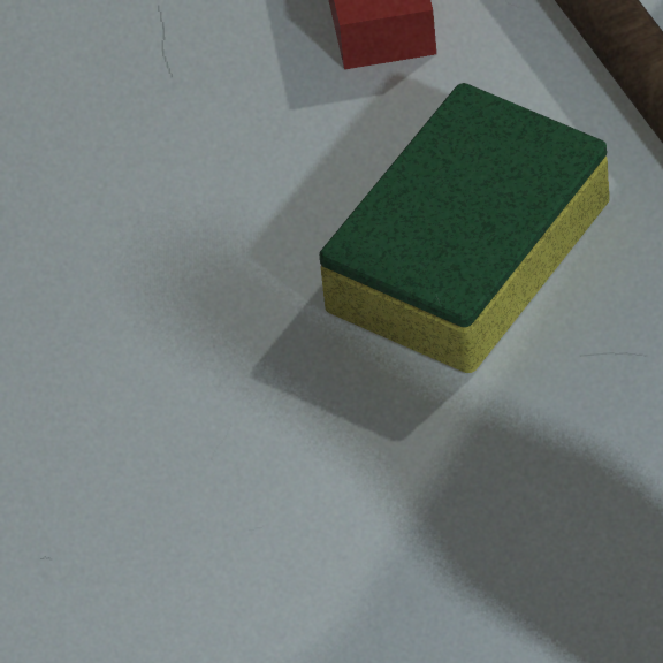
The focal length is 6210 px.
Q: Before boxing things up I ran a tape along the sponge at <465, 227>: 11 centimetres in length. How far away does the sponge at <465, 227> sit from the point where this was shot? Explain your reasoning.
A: True size ≈ 11.0 cm (your figure)
Opposite edges: (379, 334), (549, 118)
Size in pixels = √((549 − 379)² + (334 − 118)²) = 275 px
Distance = focal length × true size ÷ size in pixels = 6210 × 11.0 ÷ 275 = 248.4 cm
